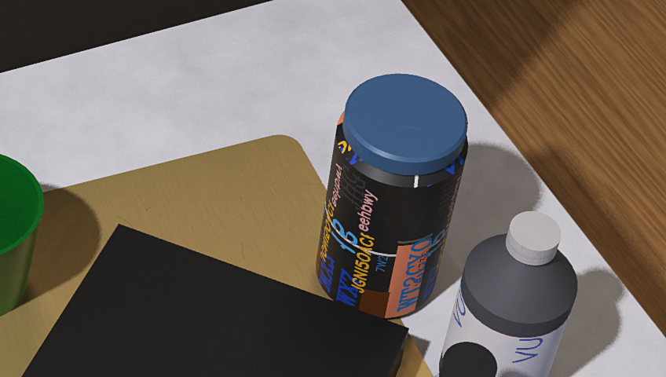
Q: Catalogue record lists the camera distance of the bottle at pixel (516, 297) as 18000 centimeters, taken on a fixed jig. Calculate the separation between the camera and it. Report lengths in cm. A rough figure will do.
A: About 91 centimeters, going by the photo. Is 18000 centimeters a typo?
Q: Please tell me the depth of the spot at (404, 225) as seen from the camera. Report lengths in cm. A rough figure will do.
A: 95 centimeters
